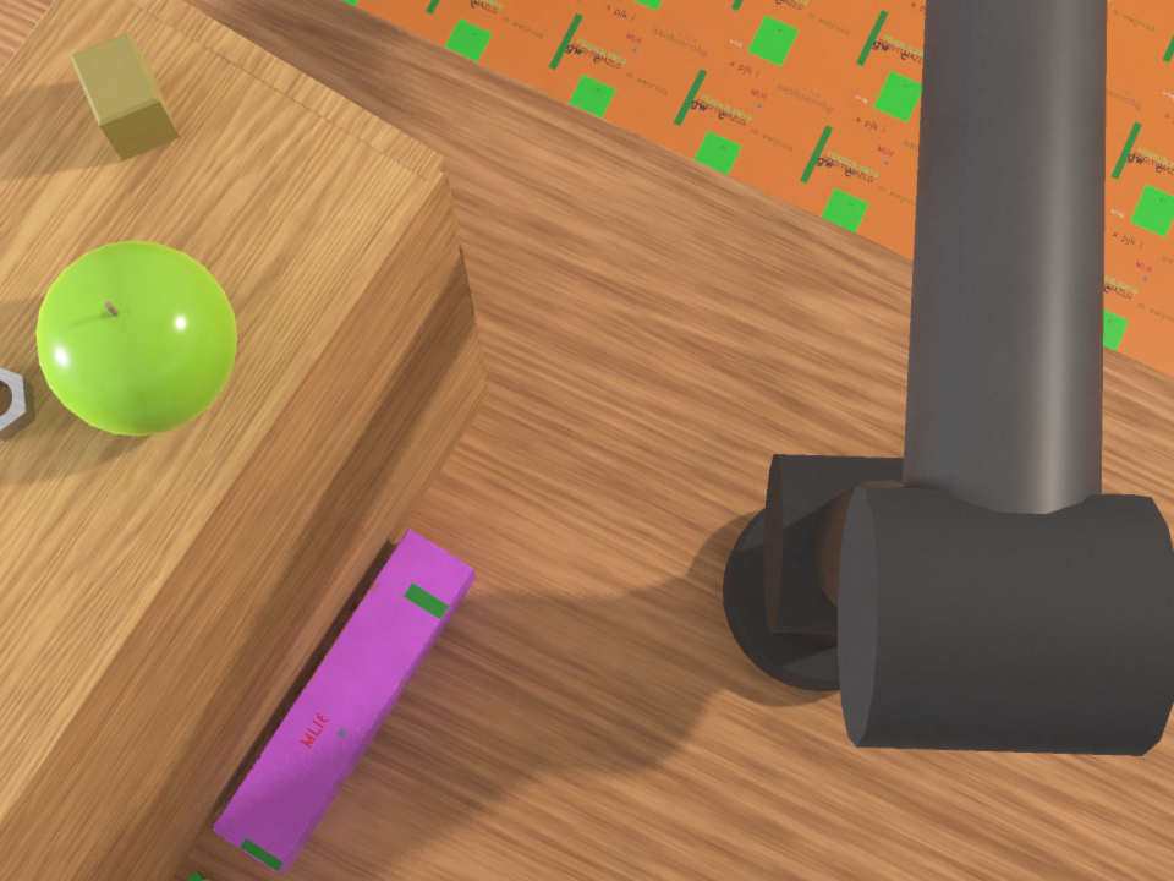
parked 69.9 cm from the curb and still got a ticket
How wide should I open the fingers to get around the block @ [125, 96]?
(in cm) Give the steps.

Depth: about 69.5 cm
Edges: (93, 109), (155, 83)
Span in the image = sqrt((155 - 93)^2 + (109 - 83)^2) = 67 px
Focal length: about 1770 px
Actual span = depth * span in the image / focal length = 69.5 * 67 / 1770 = 2.6 cm
